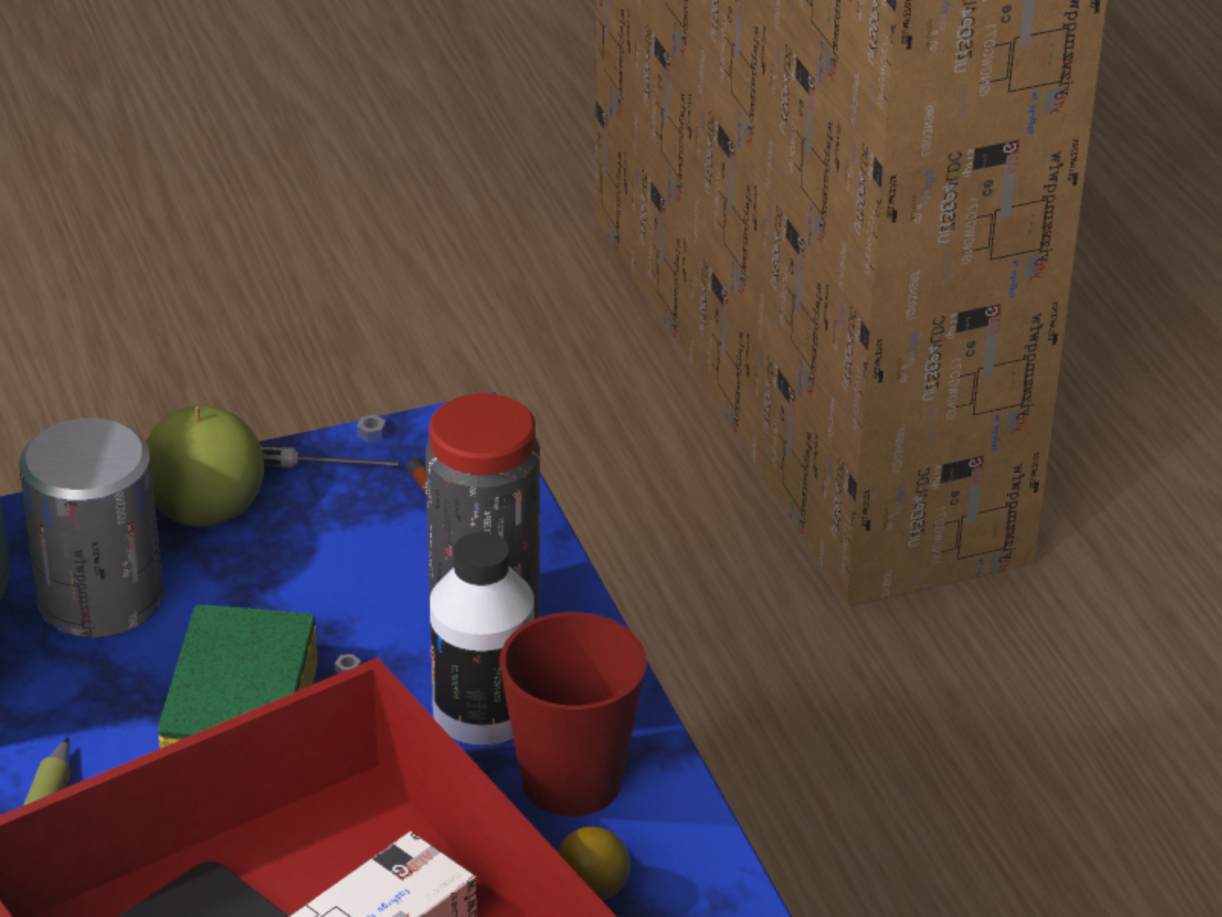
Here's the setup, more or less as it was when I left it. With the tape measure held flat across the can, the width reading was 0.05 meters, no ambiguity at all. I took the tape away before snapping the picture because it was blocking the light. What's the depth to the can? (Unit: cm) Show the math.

Real size ≈ 5.0 cm (given)
Edges: (27, 534), (156, 521)
Size in pixels = √((156 - 27)² + (534 - 521)²) = 130 px
Focal length ≈ 3320 px
Depth = focal length · real size / size in pixels = 3320 · 5.0 / 130 = 127.7 cm
